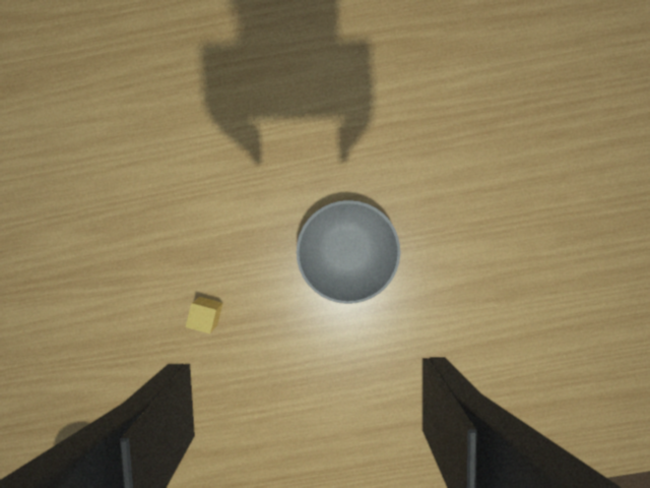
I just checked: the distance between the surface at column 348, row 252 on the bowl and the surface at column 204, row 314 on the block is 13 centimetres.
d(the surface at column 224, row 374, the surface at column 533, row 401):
28 centimetres
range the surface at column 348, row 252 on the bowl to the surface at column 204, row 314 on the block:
13 centimetres
